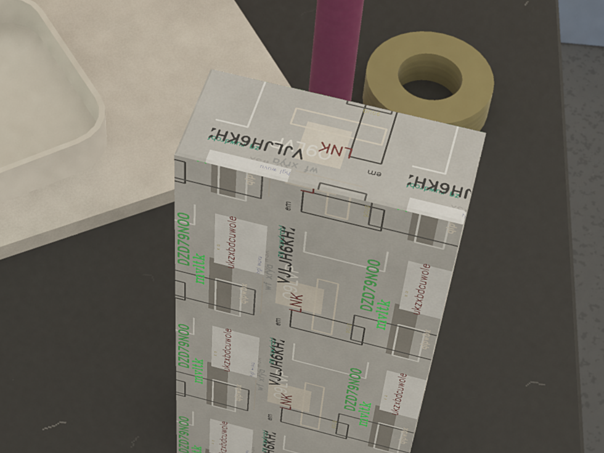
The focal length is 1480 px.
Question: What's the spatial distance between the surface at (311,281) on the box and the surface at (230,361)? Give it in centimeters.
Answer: About 6.7 cm, straight-line.

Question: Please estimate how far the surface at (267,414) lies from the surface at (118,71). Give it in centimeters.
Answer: Just about 23.6 cm.

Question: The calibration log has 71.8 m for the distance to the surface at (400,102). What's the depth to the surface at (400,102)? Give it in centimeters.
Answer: About 71.8 cm, going by the photo. Is 71.8 m a typo?

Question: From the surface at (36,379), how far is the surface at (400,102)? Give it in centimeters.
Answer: ~22.3 cm

